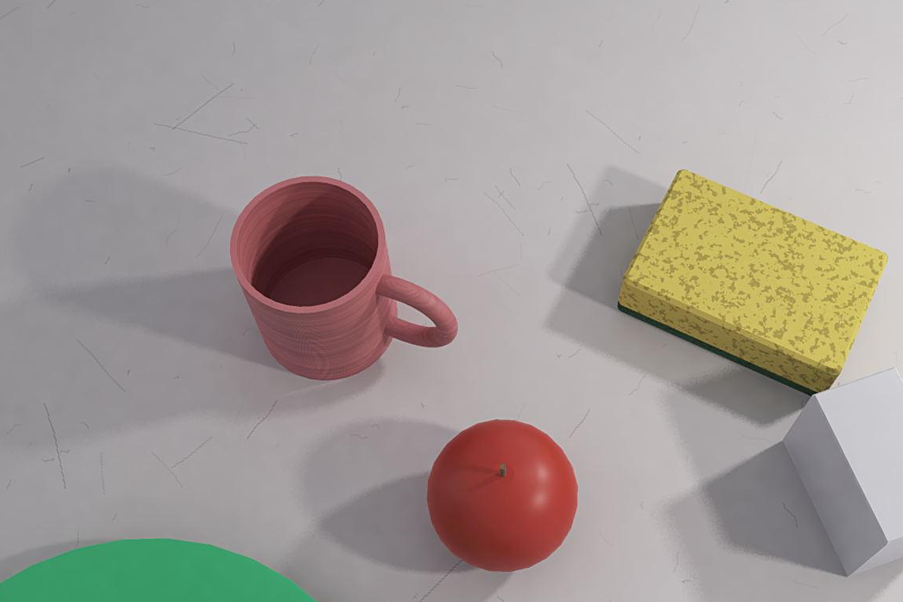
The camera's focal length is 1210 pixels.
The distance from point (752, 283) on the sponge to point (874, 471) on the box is 0.112 metres.
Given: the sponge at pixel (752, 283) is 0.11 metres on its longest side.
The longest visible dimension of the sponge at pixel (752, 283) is 0.11 metres.
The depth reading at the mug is 0.622 metres.
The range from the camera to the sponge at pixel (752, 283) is 0.581 metres.
